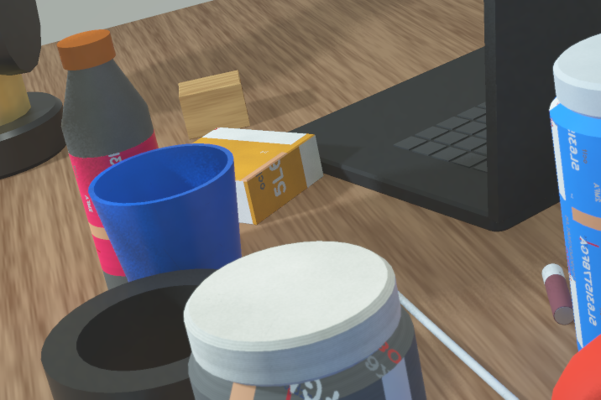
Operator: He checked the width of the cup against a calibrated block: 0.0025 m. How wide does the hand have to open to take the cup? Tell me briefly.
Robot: Roughly 0.071 m. The 0.0025 m figure must have the wrong number or unit.
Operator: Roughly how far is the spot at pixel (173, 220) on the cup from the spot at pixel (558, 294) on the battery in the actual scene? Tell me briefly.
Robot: Looks like 0.191 m.
